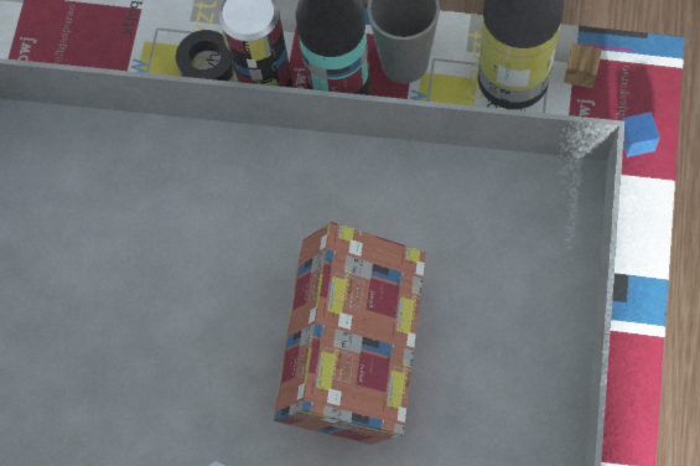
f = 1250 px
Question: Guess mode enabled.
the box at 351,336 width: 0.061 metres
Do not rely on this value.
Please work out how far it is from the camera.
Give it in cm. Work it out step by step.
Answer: Real span: about 10.8 cm
Edge pixels: (289, 323), (414, 343)
Apparent span = sqrt((414 - 289)^2 + (343 - 323)^2) = 127 px
Distance from the camera = focal length * real span / apparent span = 1250 * 10.8 / 127 = 106.3 cm
